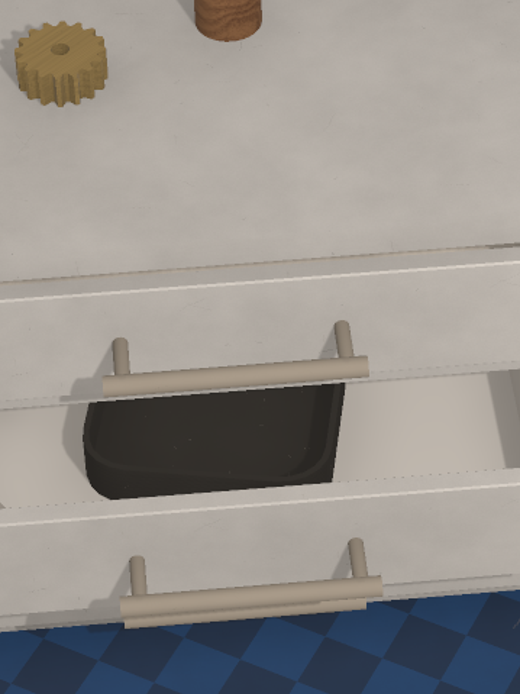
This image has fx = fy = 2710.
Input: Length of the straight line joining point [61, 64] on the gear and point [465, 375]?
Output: 0.29 metres
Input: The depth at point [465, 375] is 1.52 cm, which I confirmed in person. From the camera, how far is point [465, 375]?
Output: 1.52 cm can't be right. It looks like about 1.52 metres.
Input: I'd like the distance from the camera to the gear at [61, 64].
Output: 1.41 metres
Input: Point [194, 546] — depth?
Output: 1.38 metres
